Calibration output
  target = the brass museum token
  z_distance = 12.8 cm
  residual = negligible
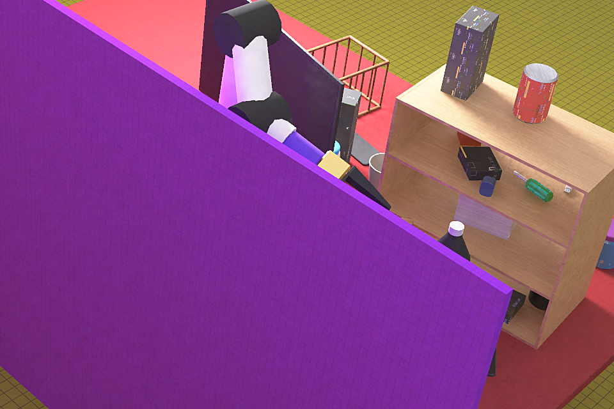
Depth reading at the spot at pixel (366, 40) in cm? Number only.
495

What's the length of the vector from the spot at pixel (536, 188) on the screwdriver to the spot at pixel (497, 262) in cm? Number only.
18

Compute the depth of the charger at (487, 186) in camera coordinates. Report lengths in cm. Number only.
259

